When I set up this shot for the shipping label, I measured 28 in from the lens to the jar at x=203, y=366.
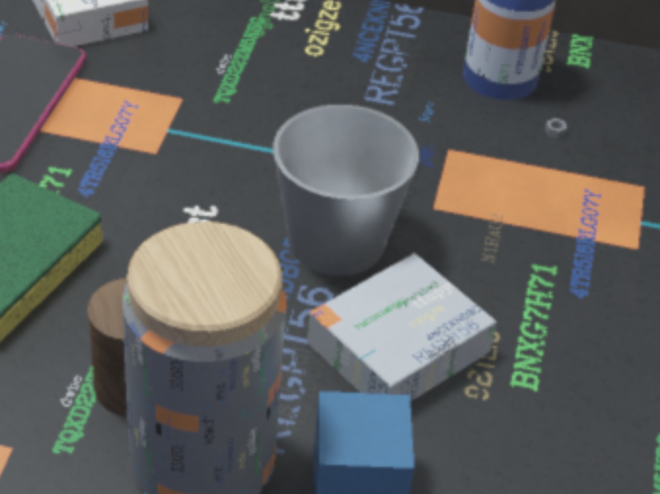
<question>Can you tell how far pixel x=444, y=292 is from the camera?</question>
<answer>35.8 in</answer>
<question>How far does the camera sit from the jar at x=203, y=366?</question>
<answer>28 in</answer>
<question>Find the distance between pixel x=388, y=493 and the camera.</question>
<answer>31.3 in</answer>
